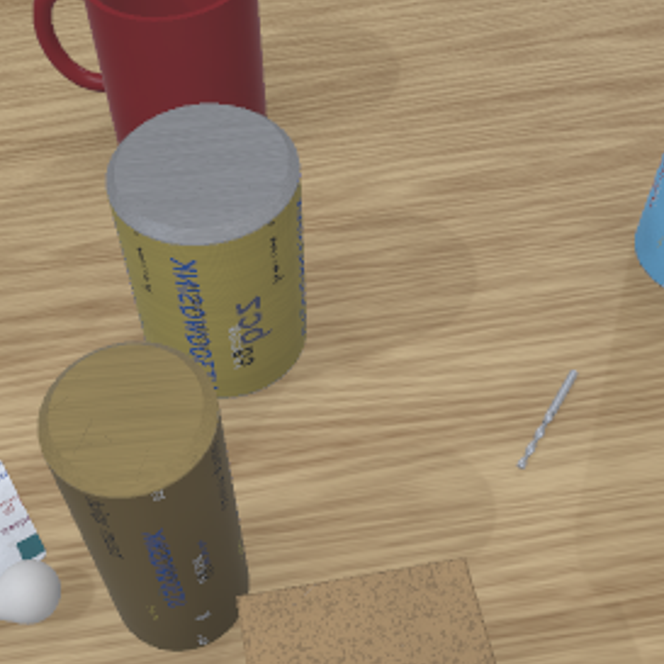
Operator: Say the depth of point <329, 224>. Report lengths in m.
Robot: 0.51 meters
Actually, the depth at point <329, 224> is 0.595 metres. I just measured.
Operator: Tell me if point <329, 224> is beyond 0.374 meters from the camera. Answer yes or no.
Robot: yes
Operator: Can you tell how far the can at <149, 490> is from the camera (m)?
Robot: 0.322 meters
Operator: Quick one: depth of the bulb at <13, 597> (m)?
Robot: 0.432 meters
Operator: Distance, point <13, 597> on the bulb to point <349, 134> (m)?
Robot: 0.35 meters
